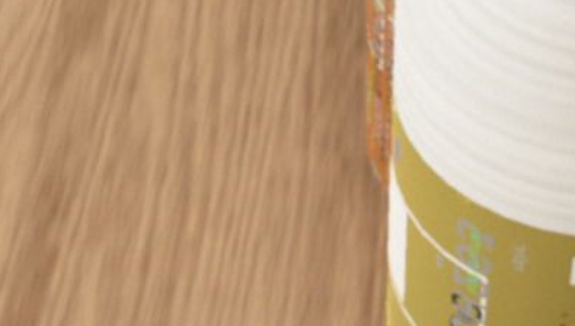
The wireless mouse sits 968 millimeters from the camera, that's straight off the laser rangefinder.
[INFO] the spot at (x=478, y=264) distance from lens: 368 millimeters.
